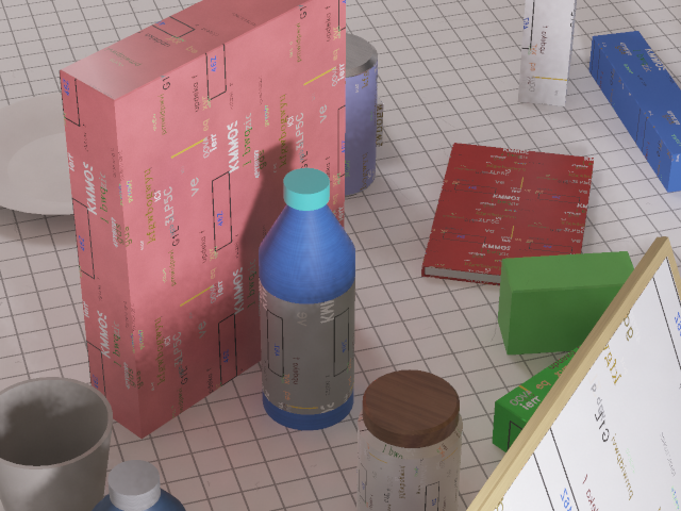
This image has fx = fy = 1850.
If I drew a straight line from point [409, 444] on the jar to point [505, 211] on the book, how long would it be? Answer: 38 cm
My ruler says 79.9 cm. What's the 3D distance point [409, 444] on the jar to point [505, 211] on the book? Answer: 79.9 cm
